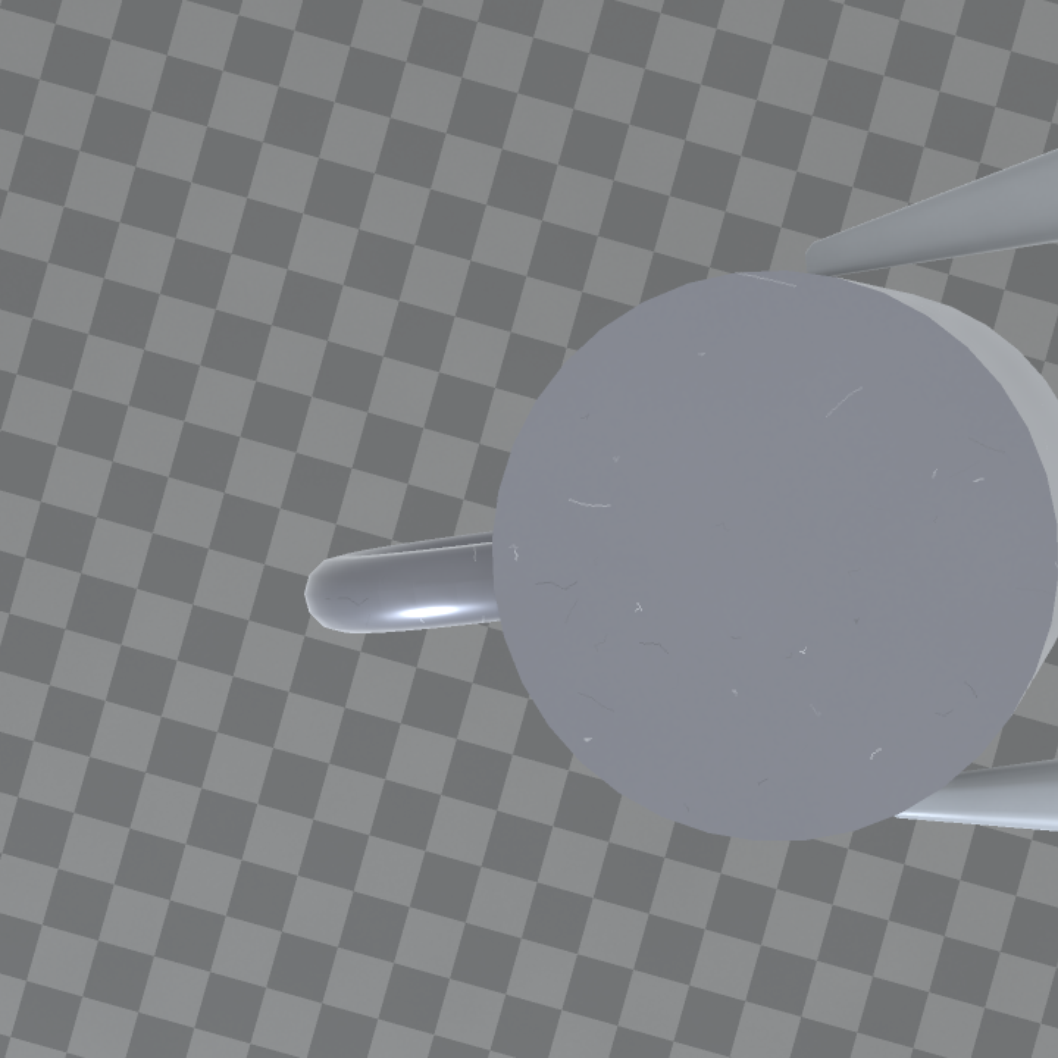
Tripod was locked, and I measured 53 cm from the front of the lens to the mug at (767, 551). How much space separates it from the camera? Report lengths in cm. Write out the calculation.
Depth ~ 53.0 cm (your figure)
There's nothing to calculate: the depth is 53.0 cm.
